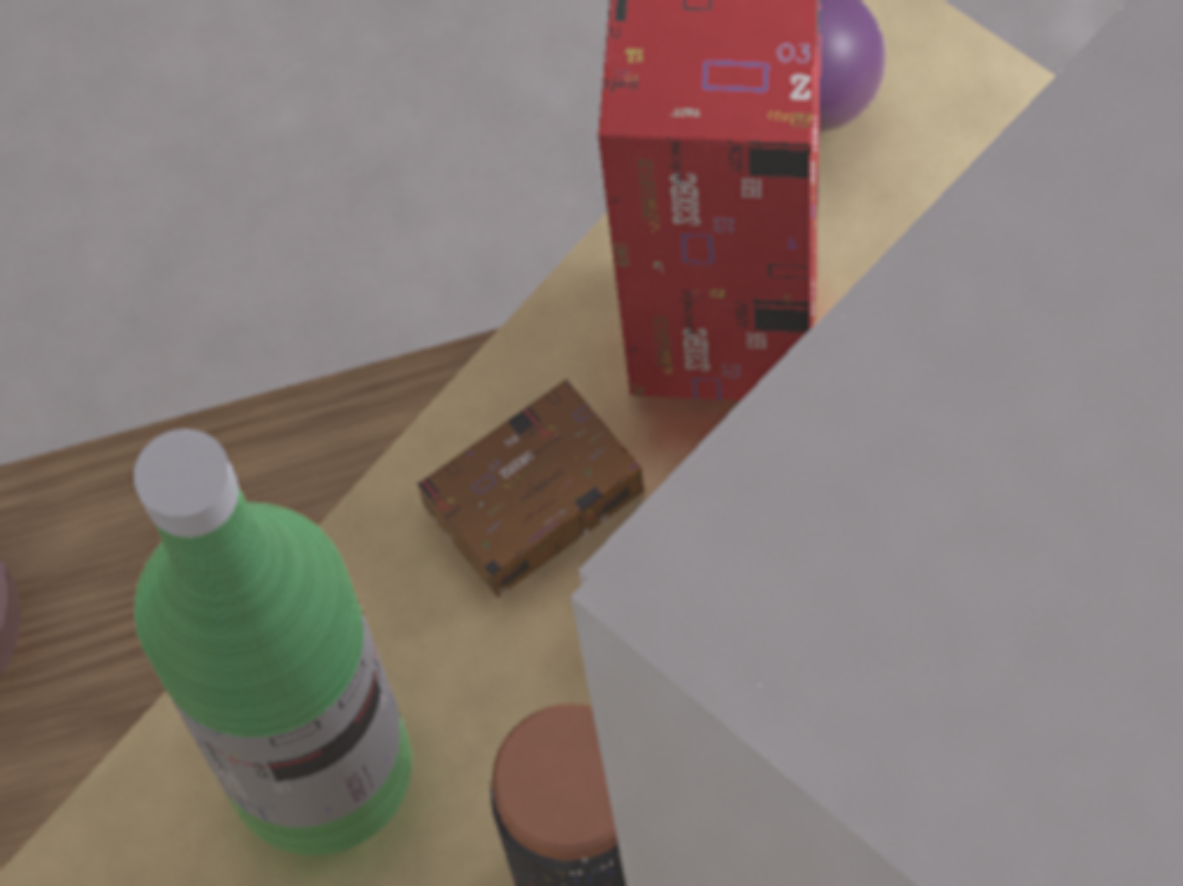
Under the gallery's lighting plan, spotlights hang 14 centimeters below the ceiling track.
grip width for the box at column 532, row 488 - 5.7 centimeters
